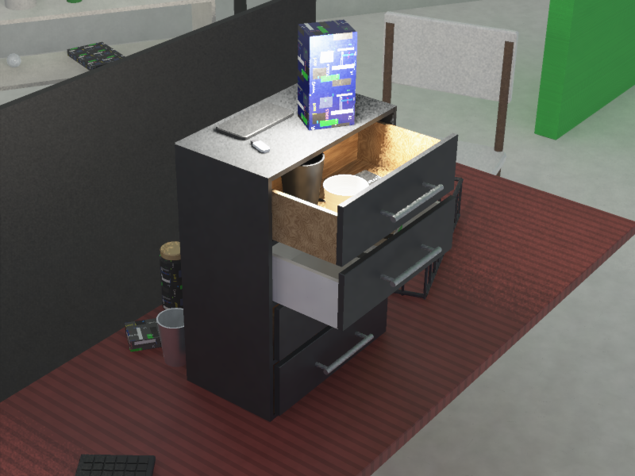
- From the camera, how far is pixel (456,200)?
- 2.74 m
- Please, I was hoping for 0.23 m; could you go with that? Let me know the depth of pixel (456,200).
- 2.74 m
